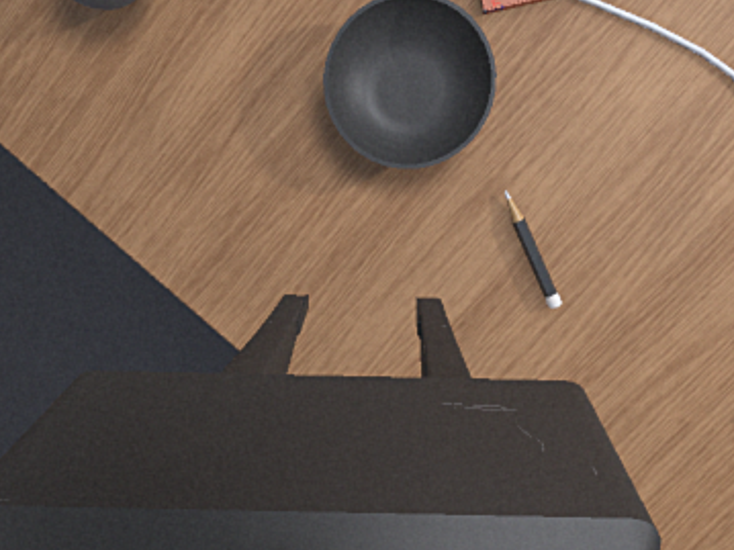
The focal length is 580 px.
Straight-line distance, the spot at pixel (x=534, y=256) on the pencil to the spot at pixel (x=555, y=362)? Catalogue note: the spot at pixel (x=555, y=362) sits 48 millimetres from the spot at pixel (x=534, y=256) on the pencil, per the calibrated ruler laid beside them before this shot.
Based on your figure, 48 millimetres.
